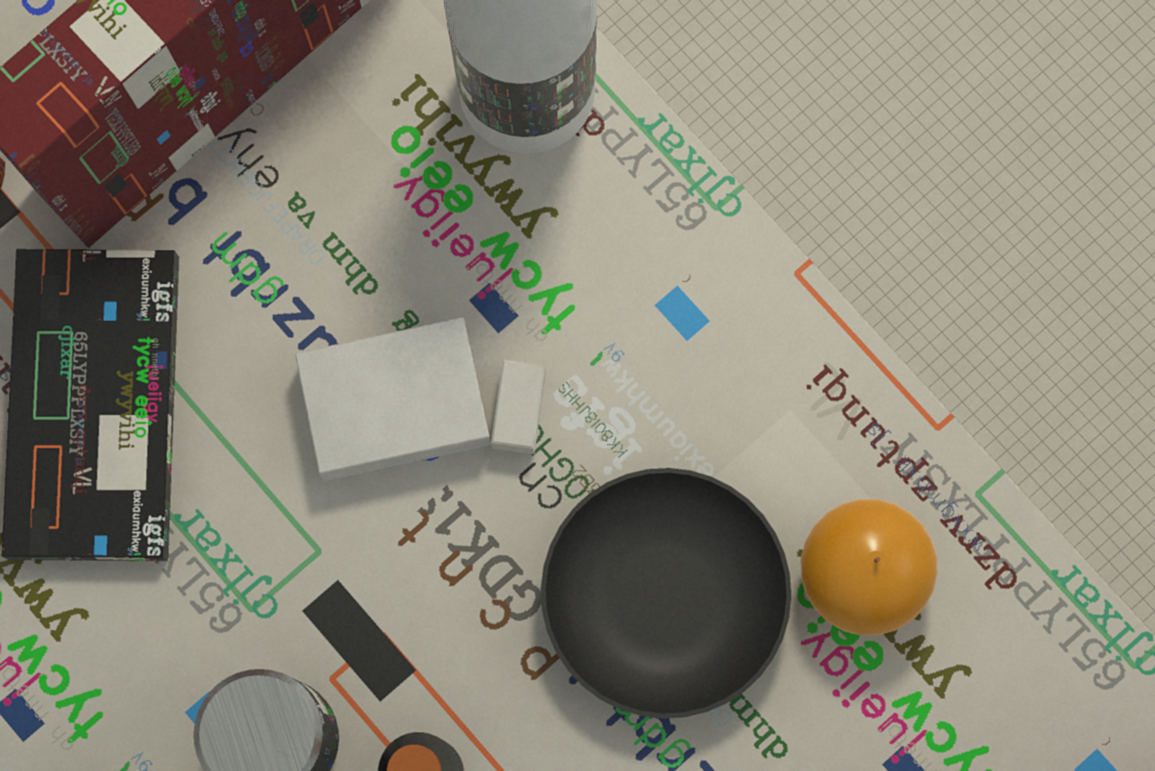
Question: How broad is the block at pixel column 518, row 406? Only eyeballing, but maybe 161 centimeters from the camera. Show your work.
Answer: Distance from the camera ≈ 153.8 cm
Edges: (496, 403), (540, 410)
Apparent span = √((540 − 496)² + (410 − 403)²) = 45 px
Focal length ≈ 2480 px
Actual span = distance from the camera × apparent span / focal length = 153.8 × 45 / 2480 = 2.8 cm
